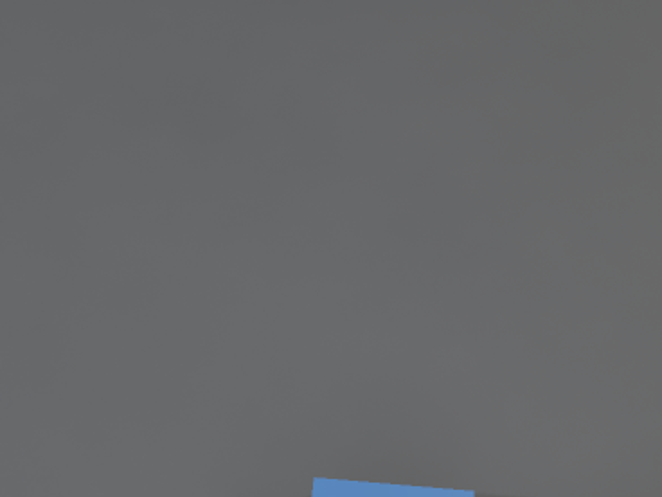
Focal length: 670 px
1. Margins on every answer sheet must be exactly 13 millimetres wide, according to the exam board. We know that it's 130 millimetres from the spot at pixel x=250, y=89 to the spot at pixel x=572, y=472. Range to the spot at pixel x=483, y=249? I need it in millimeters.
170 millimetres
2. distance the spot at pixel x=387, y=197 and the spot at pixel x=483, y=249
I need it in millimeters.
28 millimetres
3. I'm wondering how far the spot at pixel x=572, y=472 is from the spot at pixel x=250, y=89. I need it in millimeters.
130 millimetres
